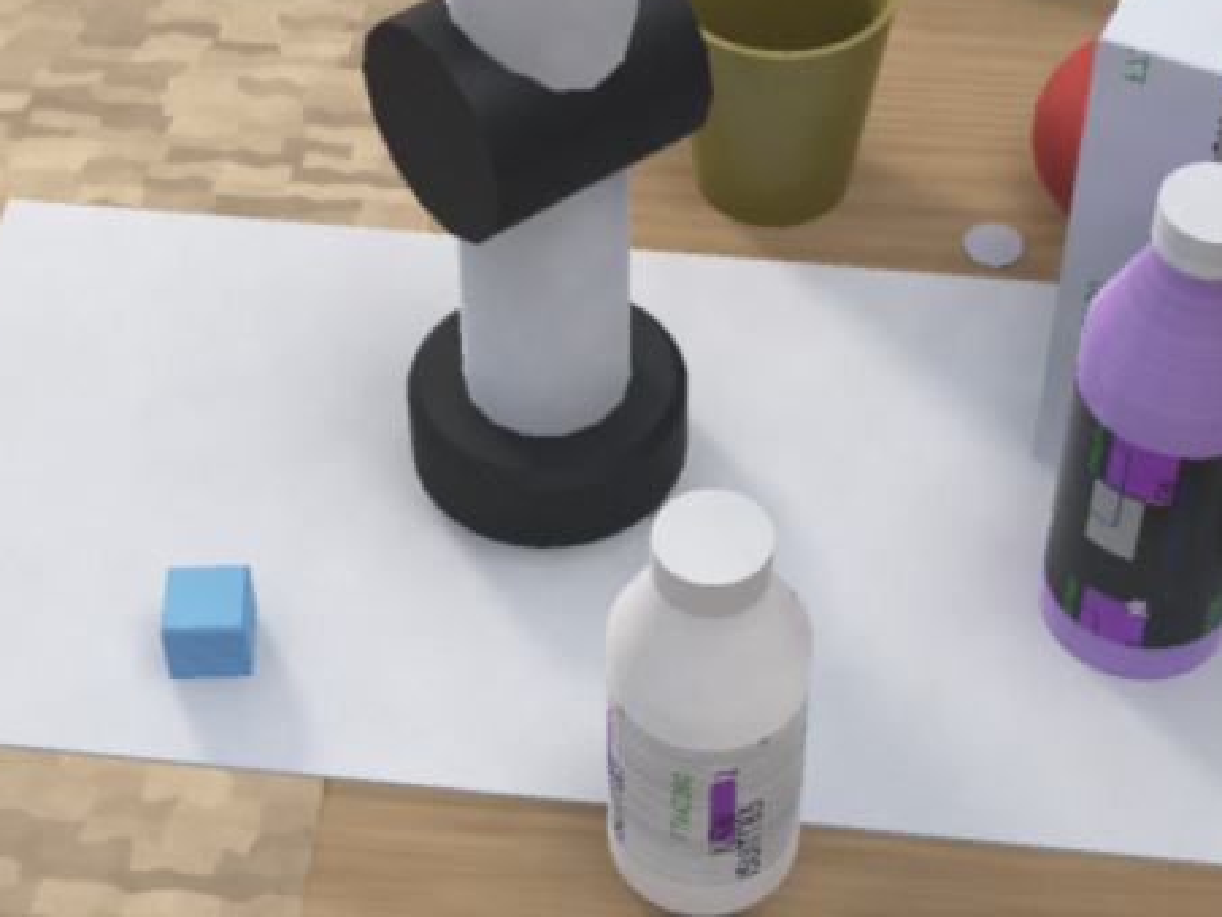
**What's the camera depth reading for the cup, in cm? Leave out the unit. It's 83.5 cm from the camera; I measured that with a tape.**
83.5

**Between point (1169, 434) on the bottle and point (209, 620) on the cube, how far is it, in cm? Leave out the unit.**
26.6

